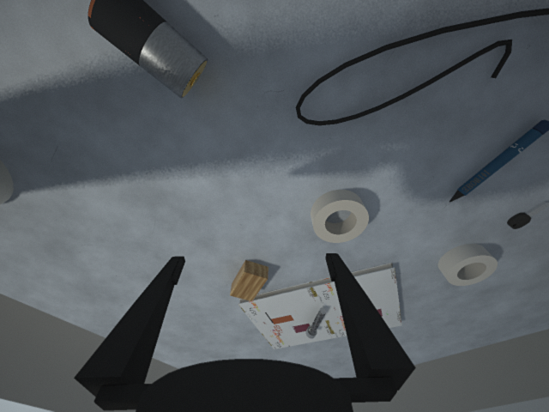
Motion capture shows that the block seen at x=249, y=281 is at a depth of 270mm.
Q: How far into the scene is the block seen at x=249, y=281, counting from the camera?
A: It's 270mm away.
